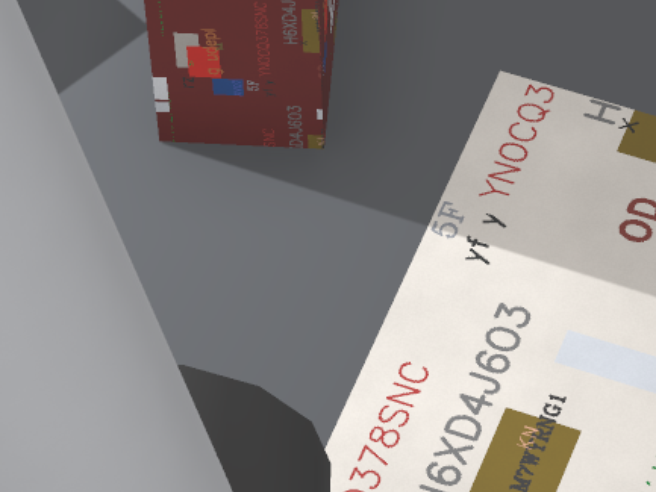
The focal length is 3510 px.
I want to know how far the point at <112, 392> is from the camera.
88 centimeters
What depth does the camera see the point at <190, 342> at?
121 centimeters
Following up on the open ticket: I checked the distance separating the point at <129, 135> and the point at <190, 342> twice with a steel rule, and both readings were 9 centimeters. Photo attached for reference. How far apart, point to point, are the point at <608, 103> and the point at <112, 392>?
40 centimeters
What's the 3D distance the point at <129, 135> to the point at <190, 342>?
9 centimeters
